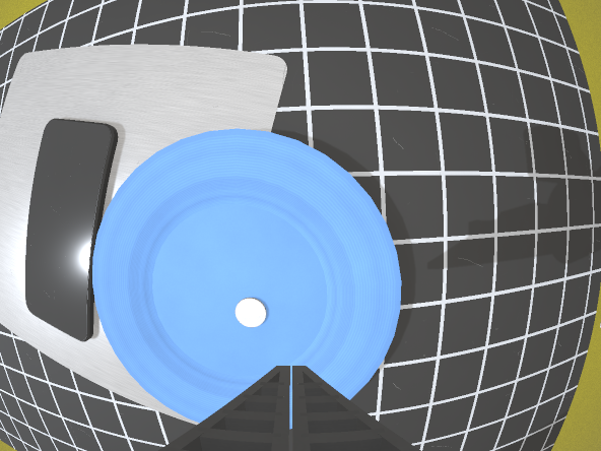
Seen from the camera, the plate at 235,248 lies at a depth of 171 mm.
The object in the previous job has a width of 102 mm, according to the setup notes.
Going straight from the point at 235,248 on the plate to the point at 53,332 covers 185 mm.
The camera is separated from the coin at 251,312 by 171 mm.
